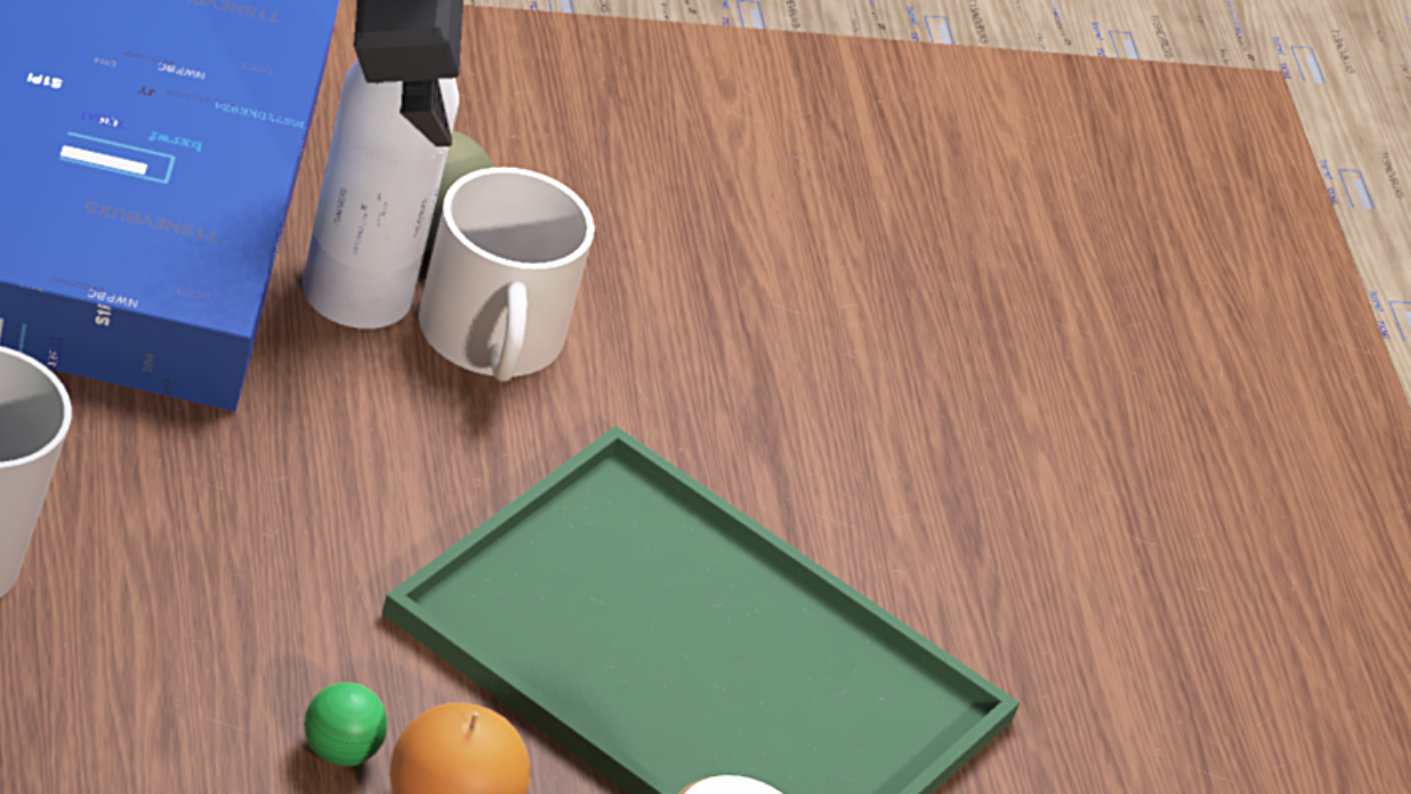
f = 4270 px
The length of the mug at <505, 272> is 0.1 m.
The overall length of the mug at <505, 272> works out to 0.1 m.
